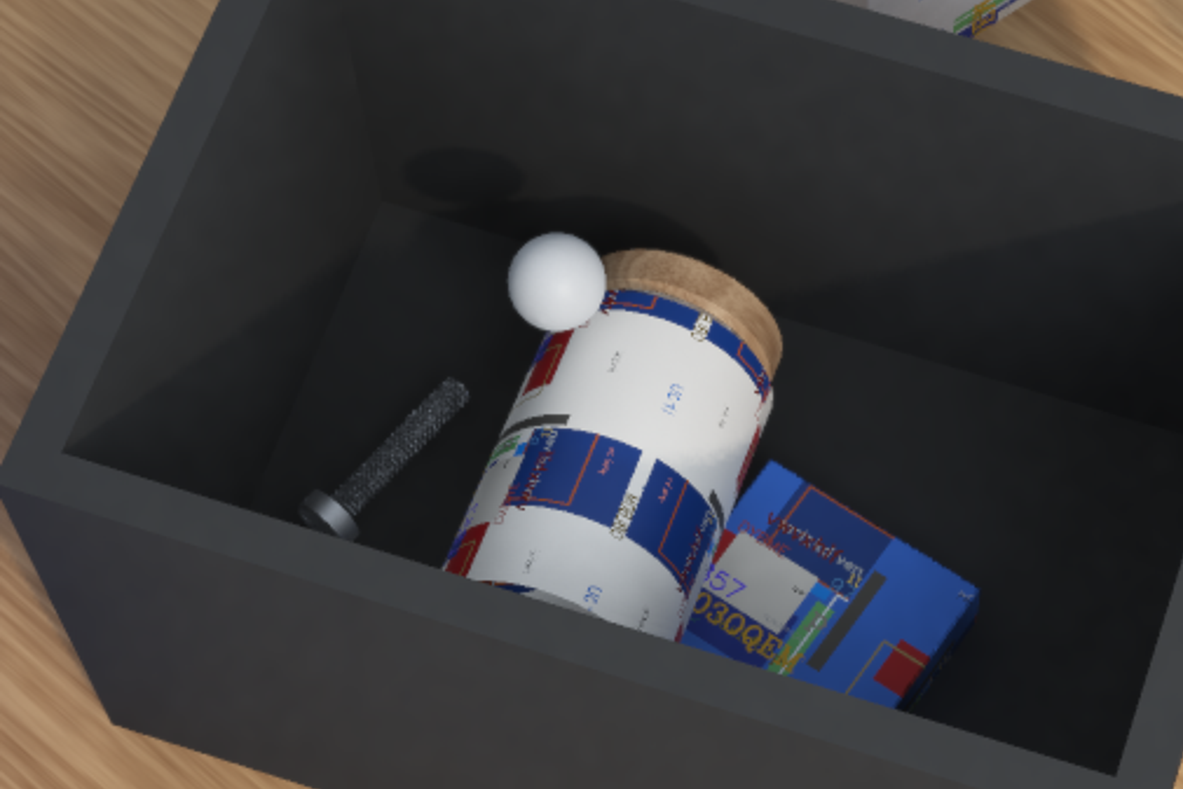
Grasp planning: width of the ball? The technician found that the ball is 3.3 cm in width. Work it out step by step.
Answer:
True span = 3.3 cm, as given
There's nothing to calculate: the width is 3.3 cm.
